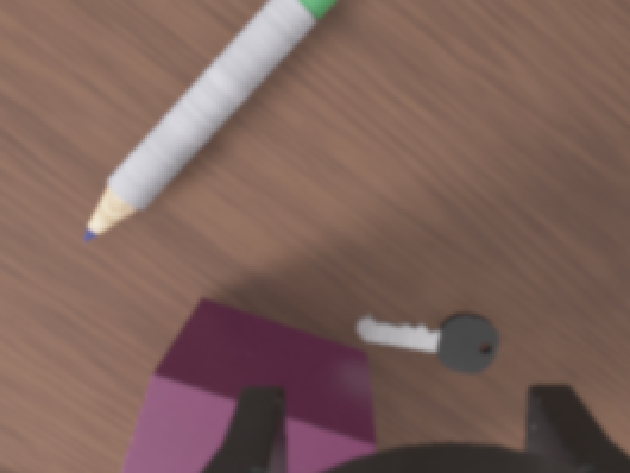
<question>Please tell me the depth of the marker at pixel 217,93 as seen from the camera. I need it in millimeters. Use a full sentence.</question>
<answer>The marker at pixel 217,93 sits 177 millimetres from the camera.</answer>
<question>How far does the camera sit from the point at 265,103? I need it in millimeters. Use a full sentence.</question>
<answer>Along the camera's viewing axis, the point at 265,103 is 189 millimetres out.</answer>
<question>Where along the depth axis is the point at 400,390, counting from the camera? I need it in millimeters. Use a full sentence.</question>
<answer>Relative to the camera, the point at 400,390 sits at a depth of 208 millimetres.</answer>
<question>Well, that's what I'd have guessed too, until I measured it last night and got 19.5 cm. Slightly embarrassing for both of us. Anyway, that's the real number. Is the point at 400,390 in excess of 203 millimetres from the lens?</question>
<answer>no</answer>
